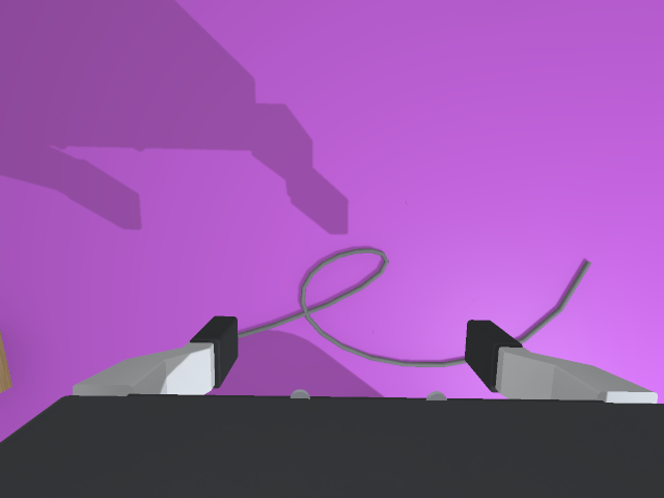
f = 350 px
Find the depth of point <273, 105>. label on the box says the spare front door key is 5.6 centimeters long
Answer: 21.7 centimeters
